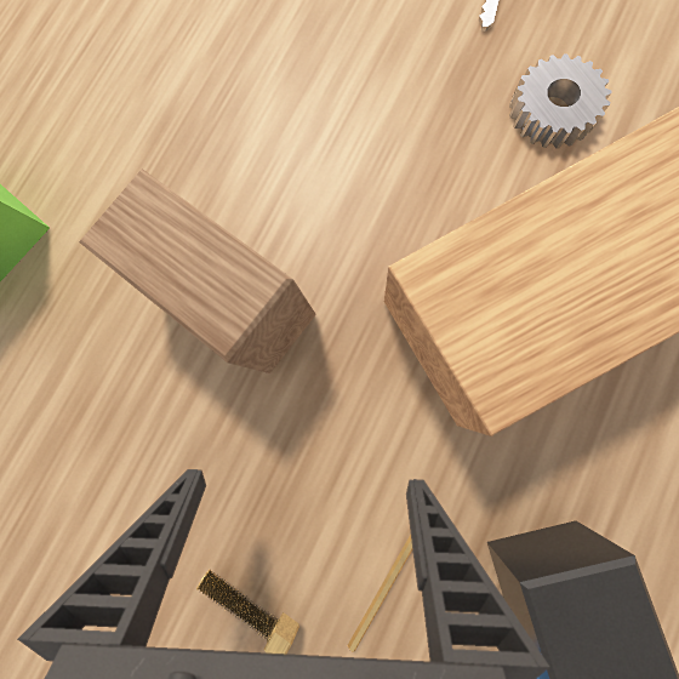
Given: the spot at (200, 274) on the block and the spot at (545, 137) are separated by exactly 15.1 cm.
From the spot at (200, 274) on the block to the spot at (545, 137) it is 15.1 cm.
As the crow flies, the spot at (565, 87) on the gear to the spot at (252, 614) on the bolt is 24.2 cm.
